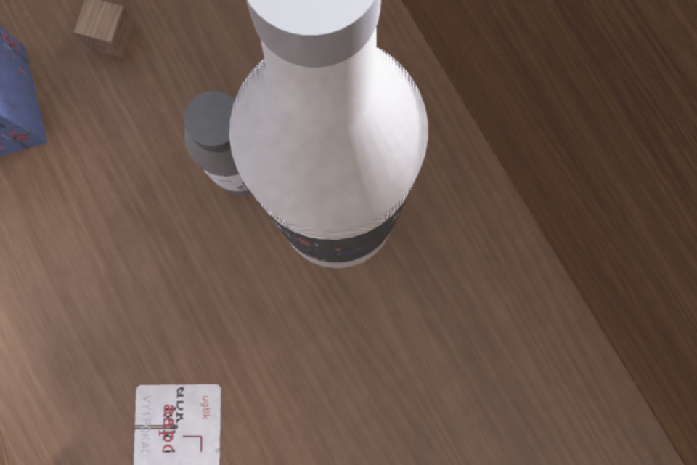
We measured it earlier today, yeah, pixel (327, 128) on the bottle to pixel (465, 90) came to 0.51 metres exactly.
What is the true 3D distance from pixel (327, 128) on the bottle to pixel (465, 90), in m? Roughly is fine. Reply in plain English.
The answer is 0.51 metres.
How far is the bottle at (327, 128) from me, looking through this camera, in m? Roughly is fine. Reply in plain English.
0.24 metres.
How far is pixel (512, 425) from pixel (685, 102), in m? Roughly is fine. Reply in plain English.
I get 0.27 metres.
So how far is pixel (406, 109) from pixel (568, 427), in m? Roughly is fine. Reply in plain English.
I get 0.34 metres.
